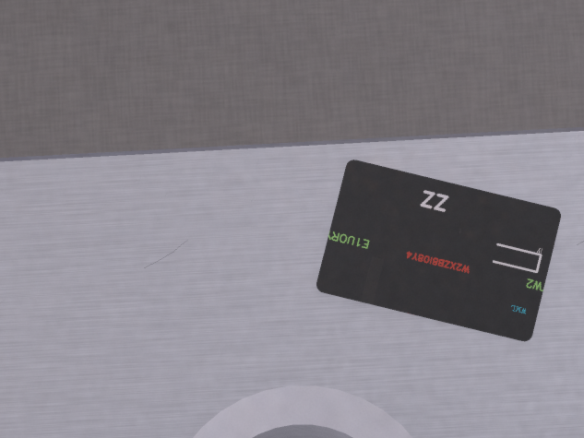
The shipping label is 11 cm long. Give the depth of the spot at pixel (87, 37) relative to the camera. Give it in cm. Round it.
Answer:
Approx. 250 cm.
